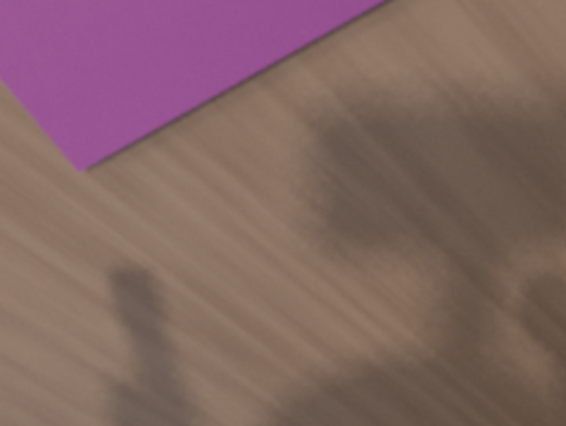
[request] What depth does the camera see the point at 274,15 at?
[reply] approximately 7.3 inches
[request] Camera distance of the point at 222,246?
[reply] approximately 9 inches
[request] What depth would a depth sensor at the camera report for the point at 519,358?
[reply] approximately 10.4 inches
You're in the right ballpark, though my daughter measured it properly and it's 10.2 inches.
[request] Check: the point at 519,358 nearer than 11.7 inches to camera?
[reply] yes
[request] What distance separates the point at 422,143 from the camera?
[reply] approximately 8.3 inches
